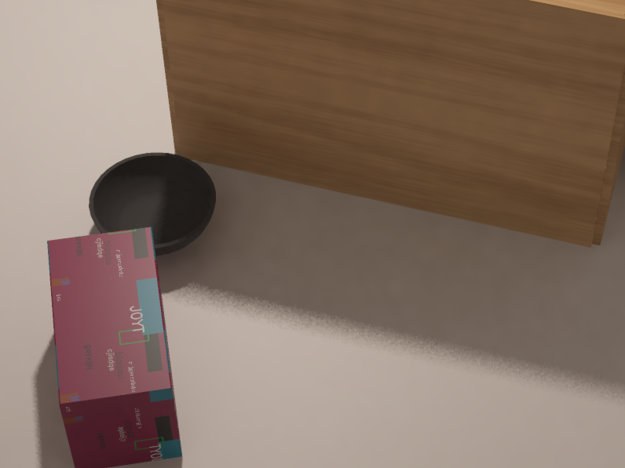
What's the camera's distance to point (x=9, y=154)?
119.6 cm from the camera.

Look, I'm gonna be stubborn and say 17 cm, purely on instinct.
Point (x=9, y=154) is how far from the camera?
Somewhere near 119.6 cm.

